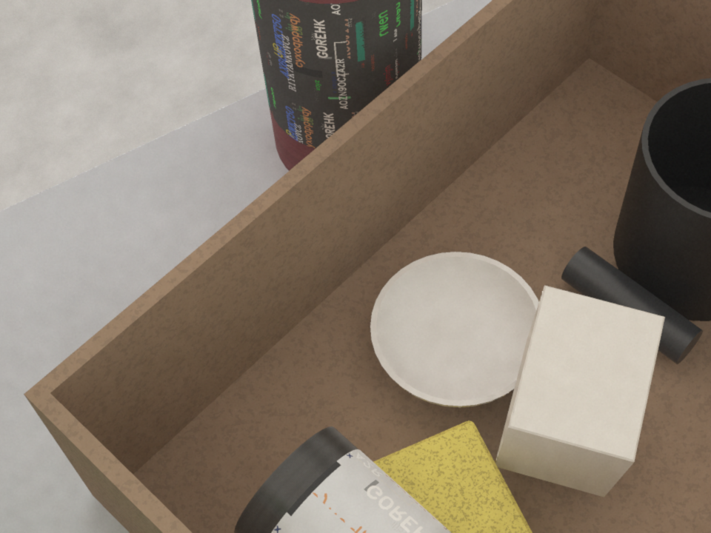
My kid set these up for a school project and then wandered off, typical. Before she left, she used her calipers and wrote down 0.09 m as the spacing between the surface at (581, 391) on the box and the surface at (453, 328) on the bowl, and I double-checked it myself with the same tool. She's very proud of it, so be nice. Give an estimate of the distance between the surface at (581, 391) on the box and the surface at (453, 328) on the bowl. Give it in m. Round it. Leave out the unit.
0.09

